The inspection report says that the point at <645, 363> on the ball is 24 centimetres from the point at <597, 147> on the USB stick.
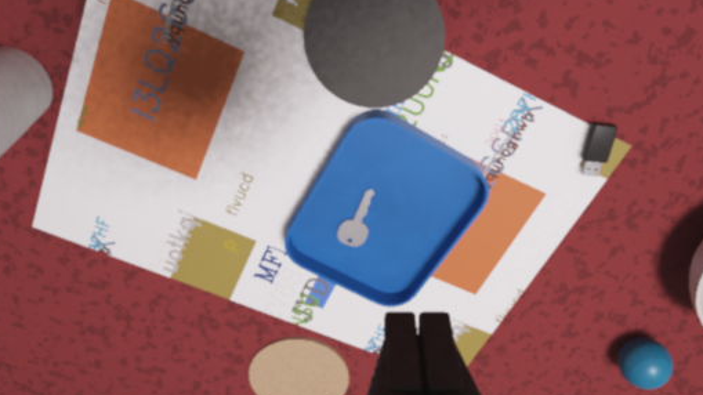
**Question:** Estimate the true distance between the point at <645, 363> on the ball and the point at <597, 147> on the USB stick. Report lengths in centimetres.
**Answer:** 24 centimetres

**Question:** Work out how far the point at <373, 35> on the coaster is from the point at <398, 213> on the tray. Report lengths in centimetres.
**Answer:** 17 centimetres

